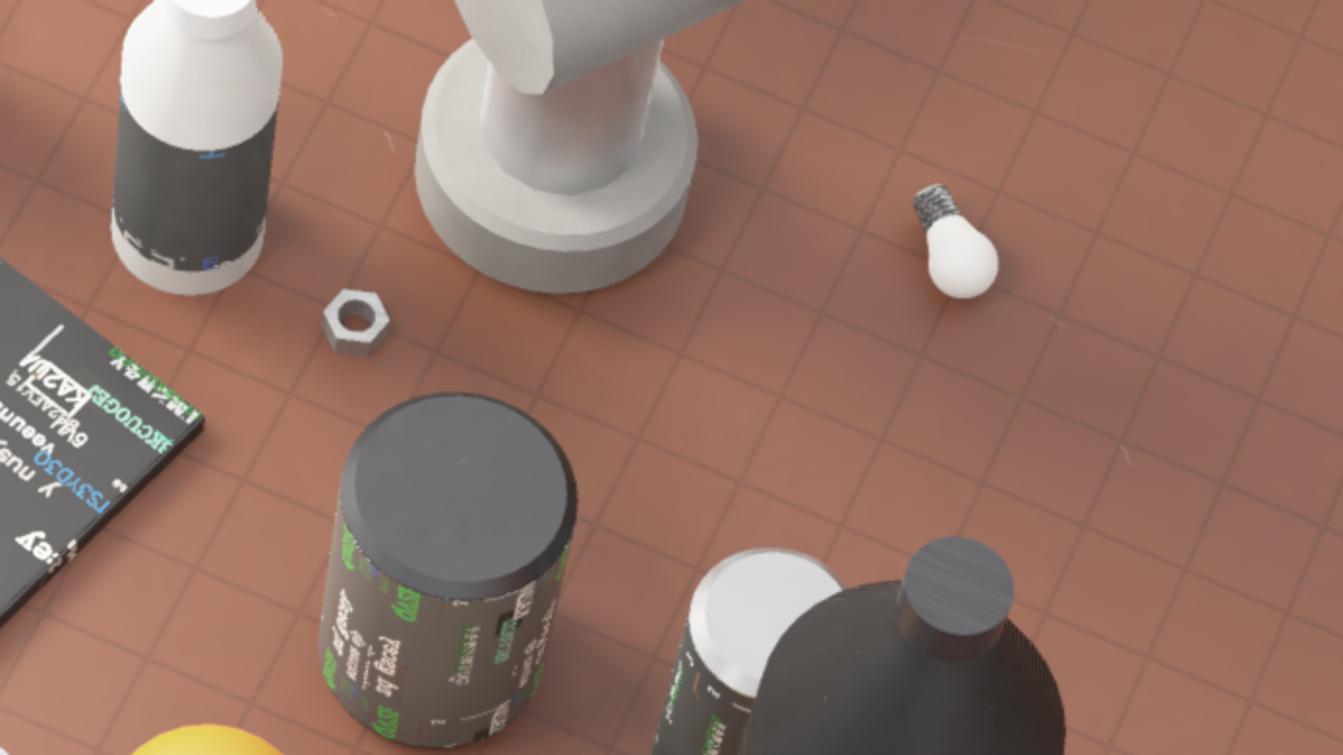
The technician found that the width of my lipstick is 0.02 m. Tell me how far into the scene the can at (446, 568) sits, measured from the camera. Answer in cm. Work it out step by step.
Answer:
Physical size ≈ 7.2 cm
Endpoints: (332, 553), (560, 587)
Size in pixels = √((560 − 332)² + (587 − 553)²) = 231 px
Focal length ≈ 5490 px
Distance = focal length × physical size ÷ size in pixels = 5490 × 7.2 ÷ 231 = 171.1 cm
